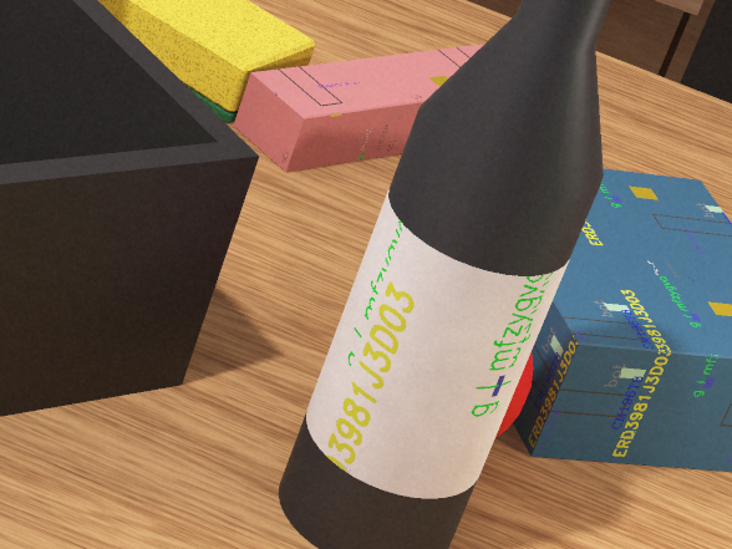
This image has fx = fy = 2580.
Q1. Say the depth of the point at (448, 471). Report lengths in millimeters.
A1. 1044 mm.

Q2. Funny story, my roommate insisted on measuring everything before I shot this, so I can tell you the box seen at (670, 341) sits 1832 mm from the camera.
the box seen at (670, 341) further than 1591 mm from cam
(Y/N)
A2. Y

